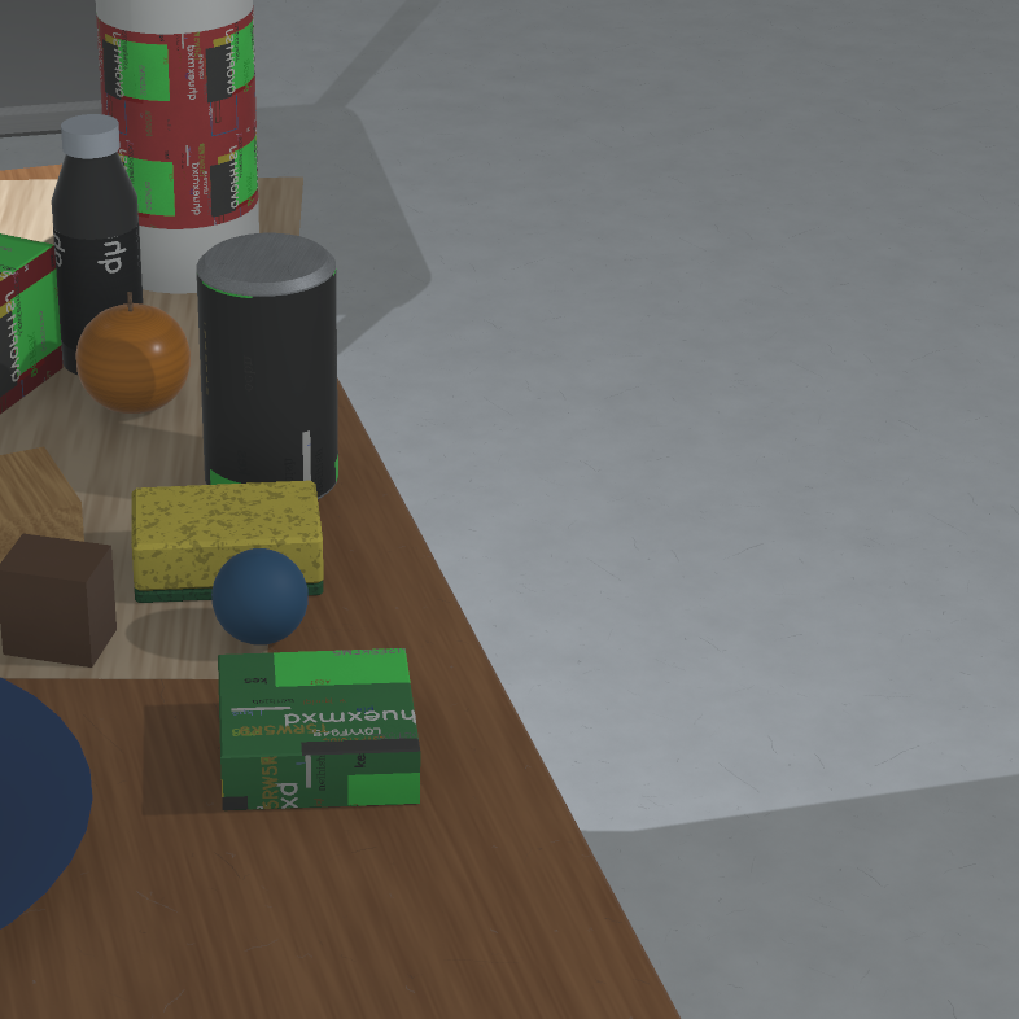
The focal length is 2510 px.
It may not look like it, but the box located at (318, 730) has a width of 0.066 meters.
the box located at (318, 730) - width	0.066 meters.
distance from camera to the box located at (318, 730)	0.852 meters.
